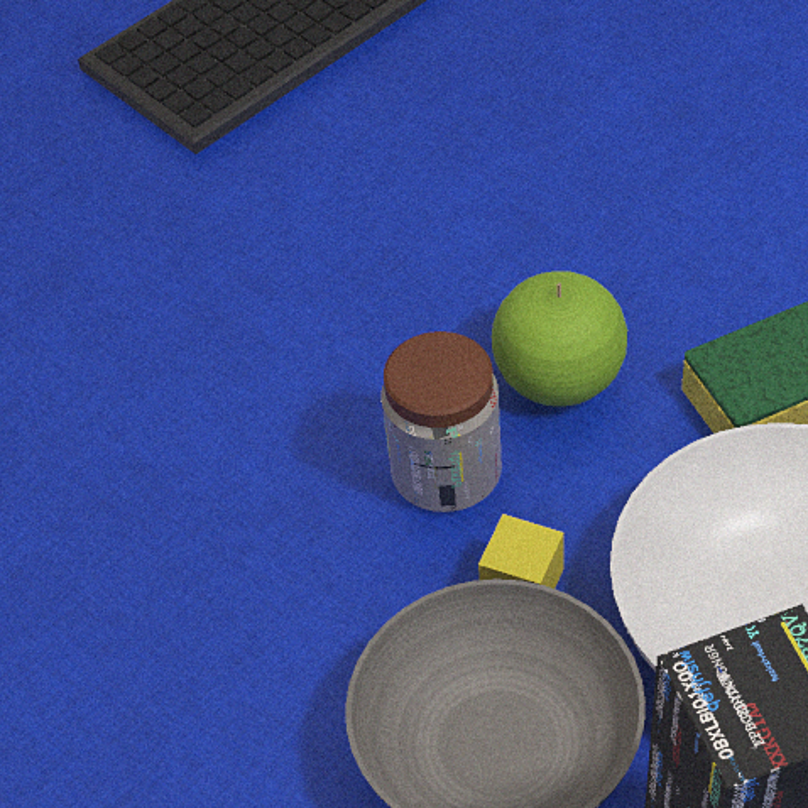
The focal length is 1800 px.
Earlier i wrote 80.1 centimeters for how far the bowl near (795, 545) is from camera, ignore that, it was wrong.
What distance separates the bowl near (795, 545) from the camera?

104.9 centimeters

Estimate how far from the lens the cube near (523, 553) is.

101 centimeters

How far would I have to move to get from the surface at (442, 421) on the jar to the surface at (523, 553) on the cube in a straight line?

8.7 centimeters

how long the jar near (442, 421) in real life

10.7 centimeters

